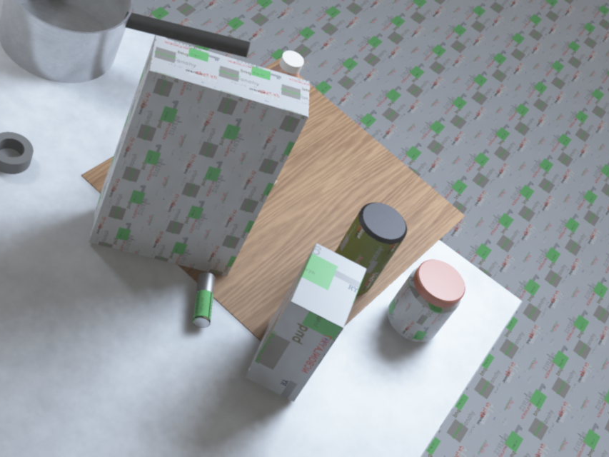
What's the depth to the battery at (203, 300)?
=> 1.37 meters
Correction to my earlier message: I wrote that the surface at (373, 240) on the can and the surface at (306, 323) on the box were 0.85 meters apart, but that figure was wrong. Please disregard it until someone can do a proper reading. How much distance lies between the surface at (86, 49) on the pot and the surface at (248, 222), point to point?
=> 0.36 meters
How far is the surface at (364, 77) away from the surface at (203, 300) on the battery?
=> 1.9 meters
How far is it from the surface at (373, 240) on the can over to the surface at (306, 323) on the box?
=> 0.2 meters
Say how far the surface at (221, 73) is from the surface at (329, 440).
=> 0.45 meters
